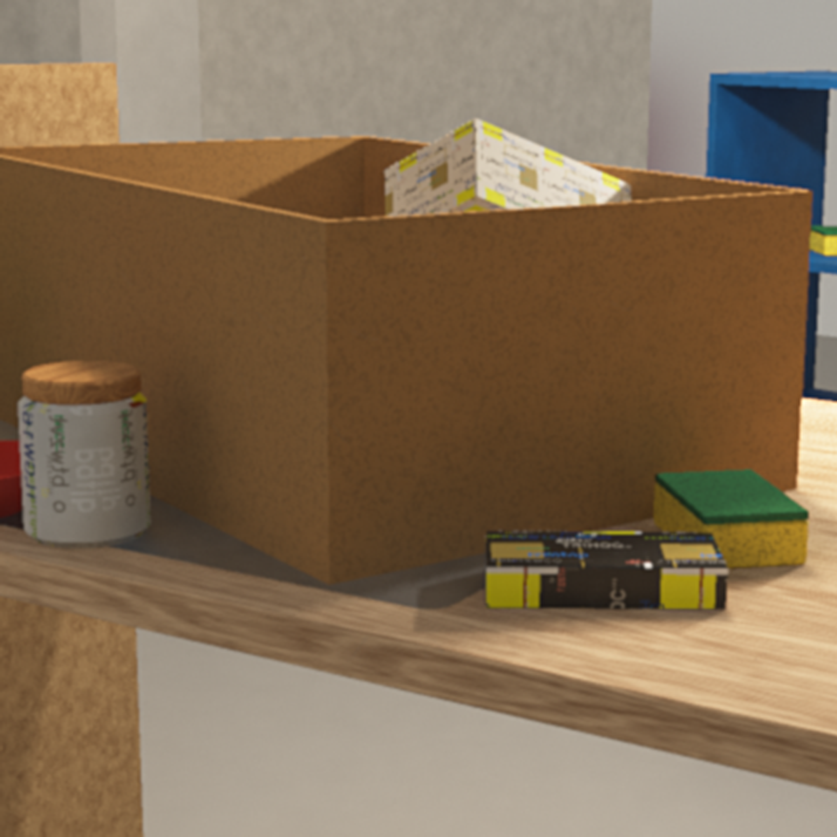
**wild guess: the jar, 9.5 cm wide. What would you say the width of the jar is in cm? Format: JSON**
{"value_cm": 7.8}

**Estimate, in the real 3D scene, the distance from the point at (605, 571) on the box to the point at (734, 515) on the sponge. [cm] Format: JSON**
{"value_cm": 11.7}

